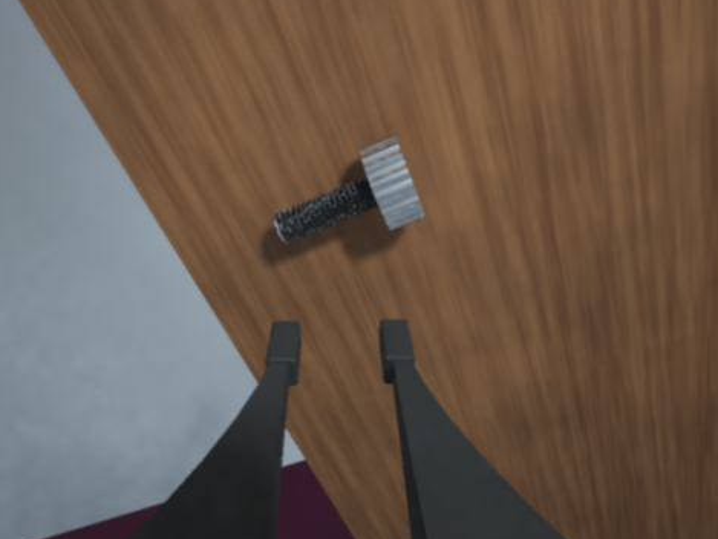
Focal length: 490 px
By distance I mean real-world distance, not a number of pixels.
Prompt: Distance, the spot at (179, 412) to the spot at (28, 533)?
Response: ~185 millimeters

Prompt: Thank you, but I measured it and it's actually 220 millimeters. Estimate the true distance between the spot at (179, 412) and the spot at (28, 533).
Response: 220 millimeters

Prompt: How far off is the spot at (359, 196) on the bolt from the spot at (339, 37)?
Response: ~78 millimeters

